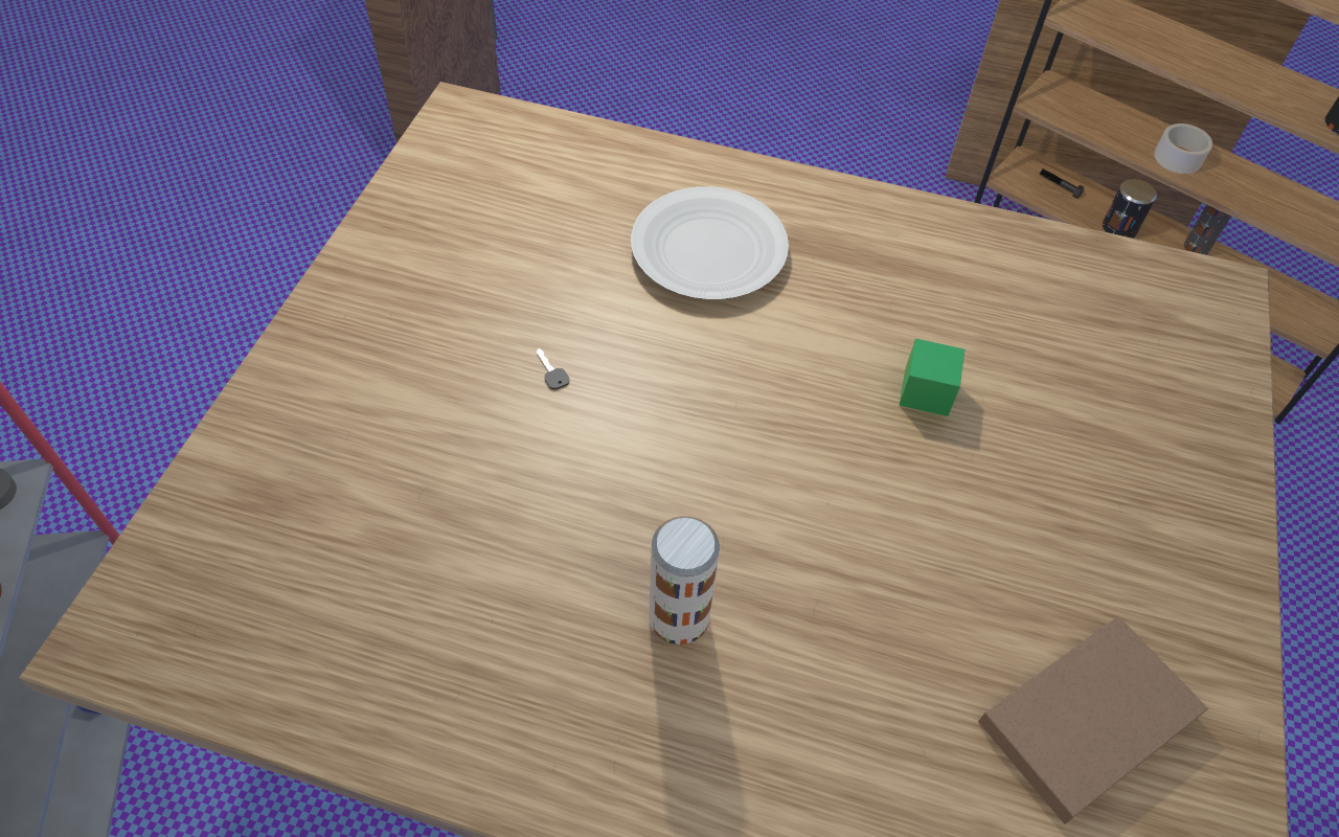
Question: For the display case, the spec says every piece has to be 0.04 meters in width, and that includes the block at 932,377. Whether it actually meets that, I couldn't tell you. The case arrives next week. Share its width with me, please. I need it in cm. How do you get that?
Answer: Depth ≈ 103.6 cm
Edges: (905, 371), (960, 383)
Apparent span = √((960 - 905)² + (383 - 371)²) = 56 px
Focal length ≈ 1070 px
Physical span = depth · apparent span / focal length = 103.6 · 56 / 1070 = 5.4 cm
